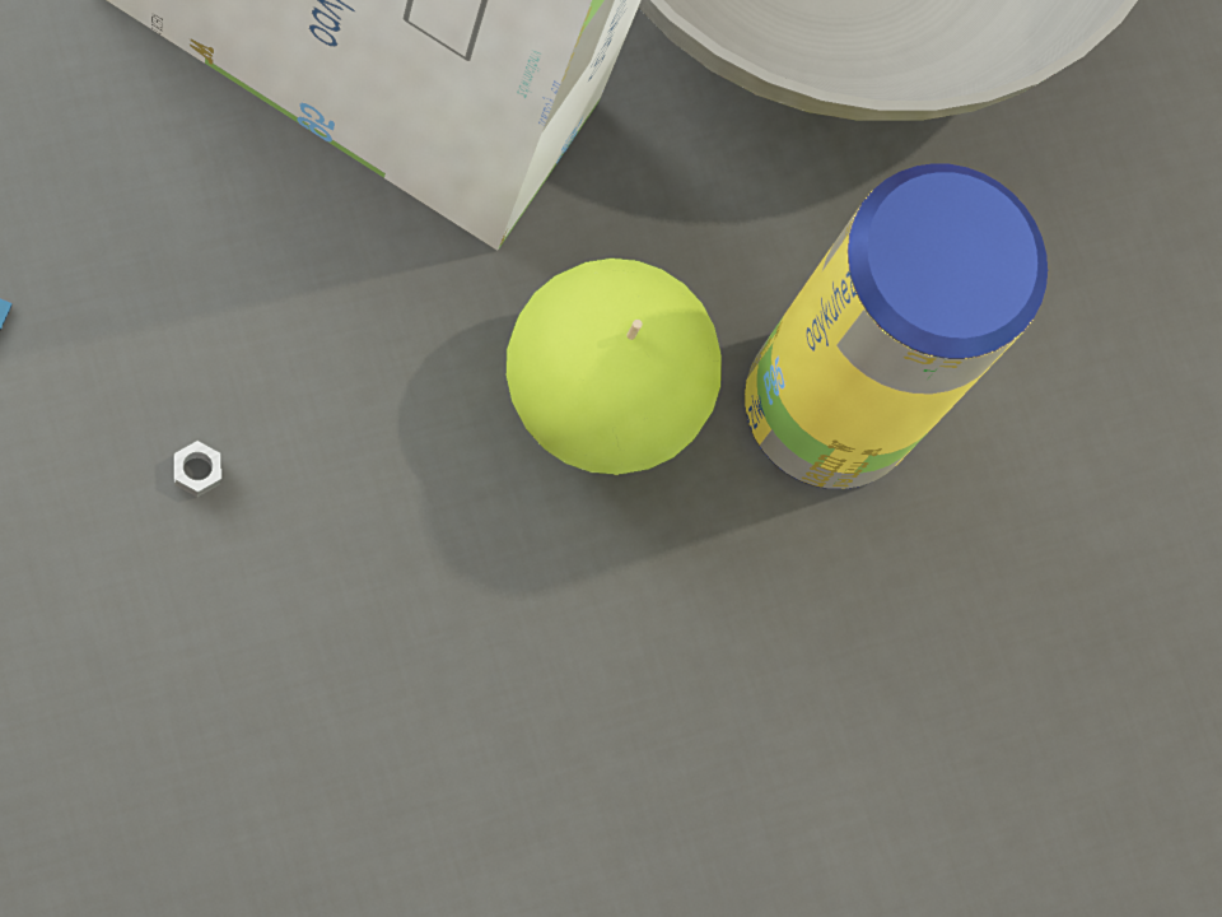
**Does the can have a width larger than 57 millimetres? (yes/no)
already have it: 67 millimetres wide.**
yes

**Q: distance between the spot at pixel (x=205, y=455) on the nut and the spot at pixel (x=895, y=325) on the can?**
279 millimetres

